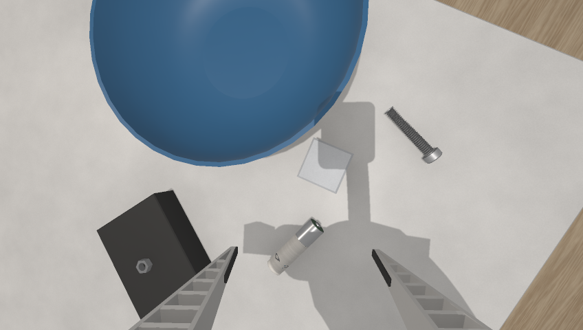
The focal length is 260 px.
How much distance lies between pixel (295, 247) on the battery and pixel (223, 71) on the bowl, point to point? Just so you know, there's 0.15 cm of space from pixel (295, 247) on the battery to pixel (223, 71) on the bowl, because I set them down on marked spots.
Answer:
I think there's been a mix-up: it looks like 0.154 metres, not 0.15 cm.
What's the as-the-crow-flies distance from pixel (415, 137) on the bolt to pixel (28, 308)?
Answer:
0.398 metres
